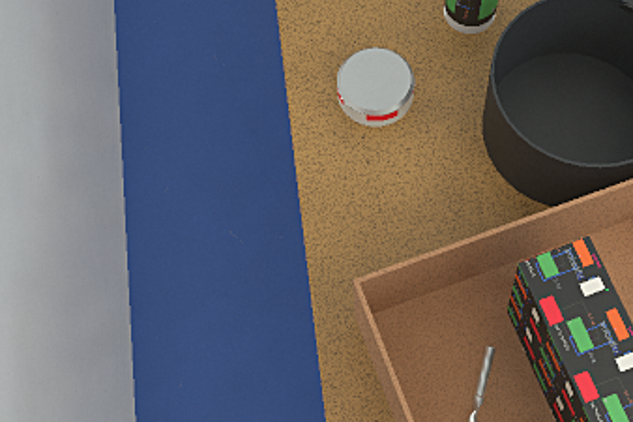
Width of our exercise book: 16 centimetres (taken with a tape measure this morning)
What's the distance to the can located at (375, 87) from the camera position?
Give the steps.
Real size: about 8.1 cm
Edges: (338, 87), (412, 87)
Size in pixels = 412 - 338 = 74 px
Focal length: about 1000 px
Depth = focal length * real size / size in pixels = 1000 * 8.1 / 74 = 109.5 cm
